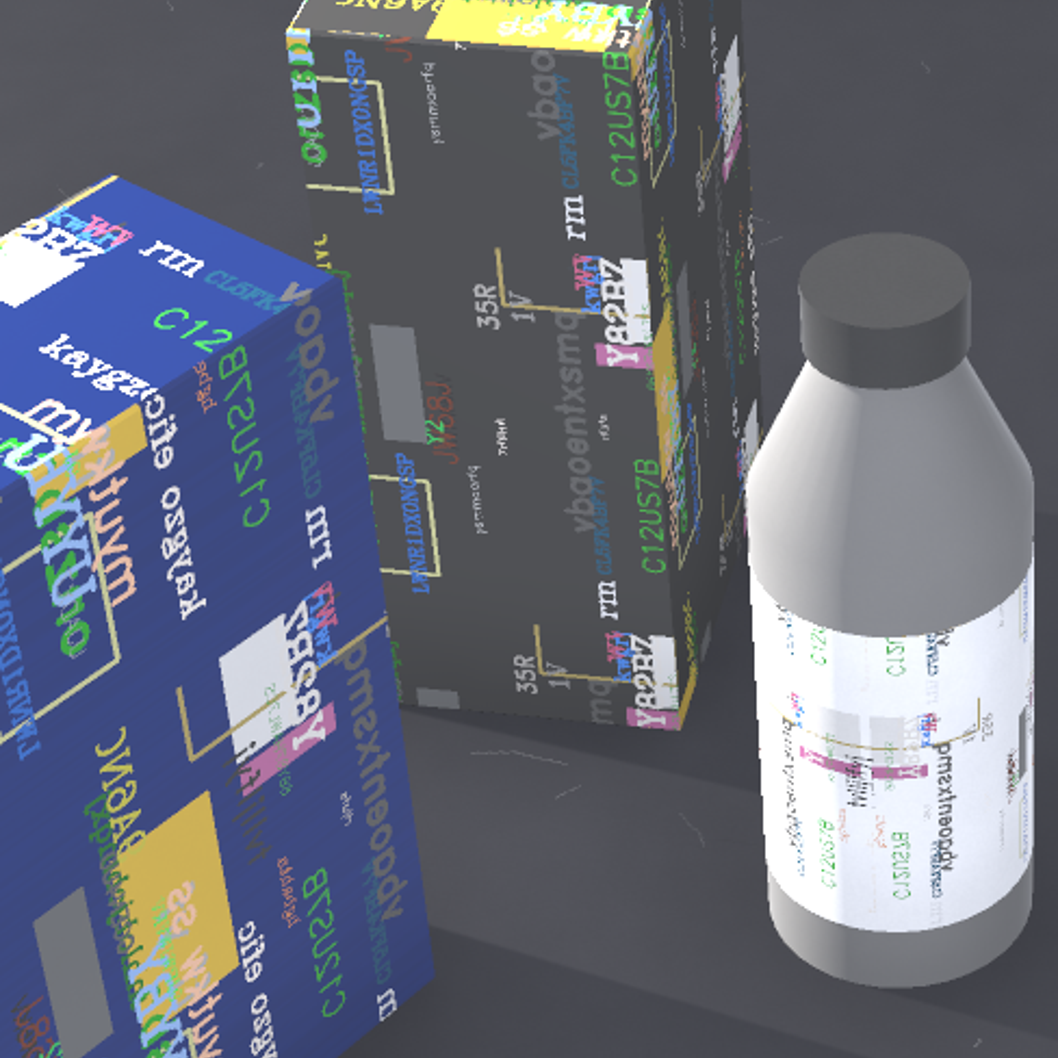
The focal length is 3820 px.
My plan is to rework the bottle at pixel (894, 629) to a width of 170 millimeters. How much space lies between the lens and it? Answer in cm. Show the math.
Actual size ≈ 5.1 cm
Endpoints: (753, 610), (1033, 610)
Size in the image = 1033 - 753 = 280 px
Depth = focal length × actual size / size in the image = 3820 × 5.1 / 280 = 69.6 cm
